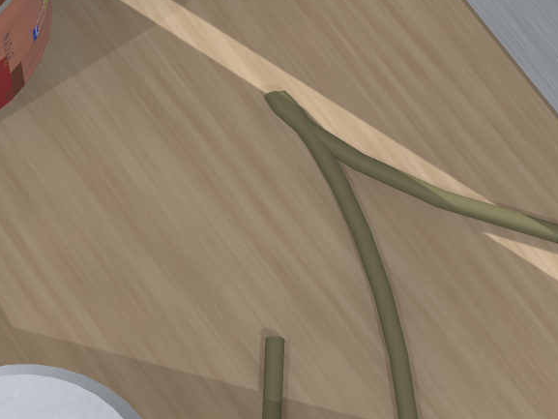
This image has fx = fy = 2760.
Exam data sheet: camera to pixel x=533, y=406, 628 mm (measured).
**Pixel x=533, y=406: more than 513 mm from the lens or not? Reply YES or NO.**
YES

